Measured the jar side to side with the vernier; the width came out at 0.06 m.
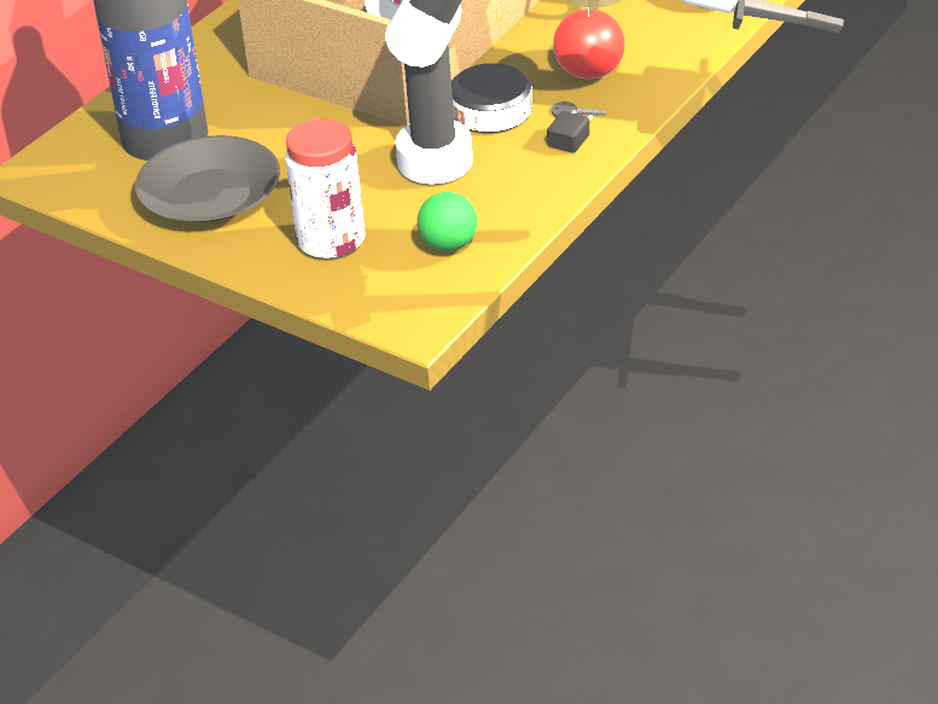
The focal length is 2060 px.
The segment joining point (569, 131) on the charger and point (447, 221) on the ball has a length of 0.19 m.
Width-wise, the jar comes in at 0.06 m.
